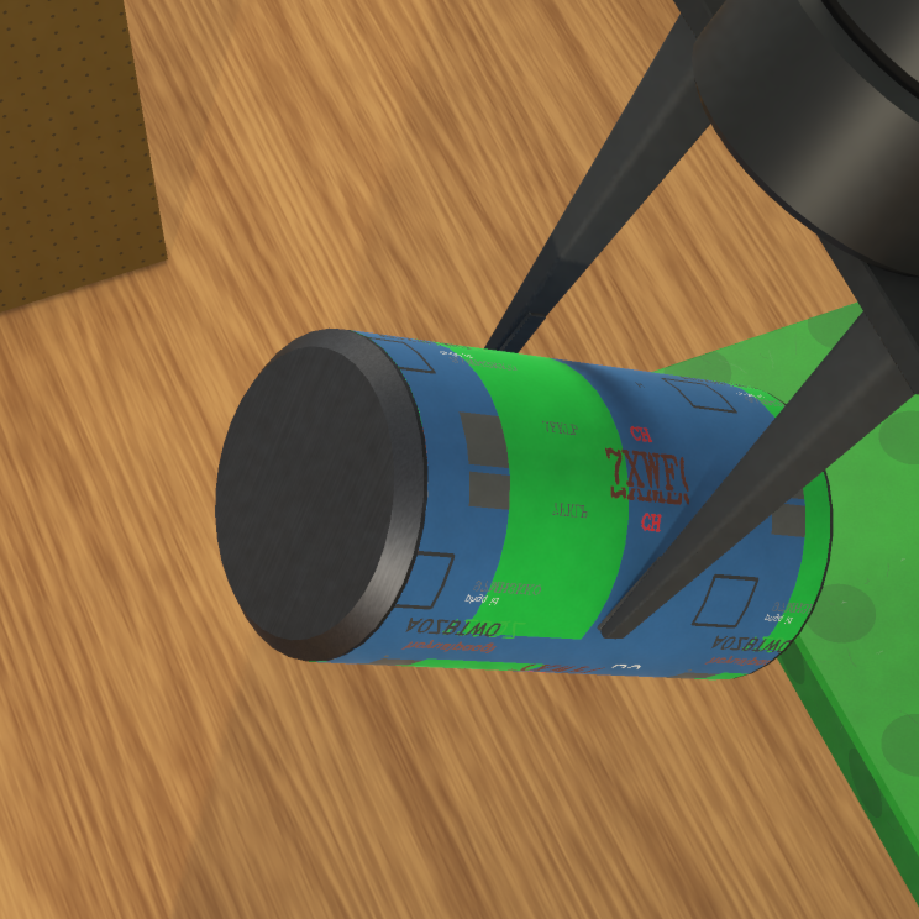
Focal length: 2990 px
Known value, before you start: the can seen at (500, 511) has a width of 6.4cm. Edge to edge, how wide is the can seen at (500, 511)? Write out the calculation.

Actual size ~ 6.4 cm, as given
Answer: 6.4 cm
